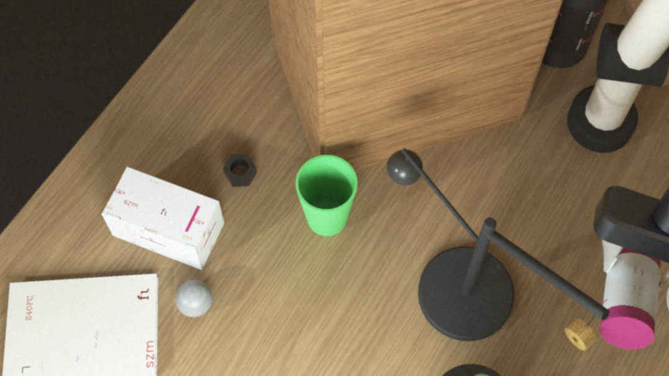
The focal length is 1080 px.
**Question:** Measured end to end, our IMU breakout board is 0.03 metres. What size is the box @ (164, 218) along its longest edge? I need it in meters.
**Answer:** 0.14

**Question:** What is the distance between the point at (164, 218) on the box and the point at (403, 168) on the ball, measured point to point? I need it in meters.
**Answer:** 0.32

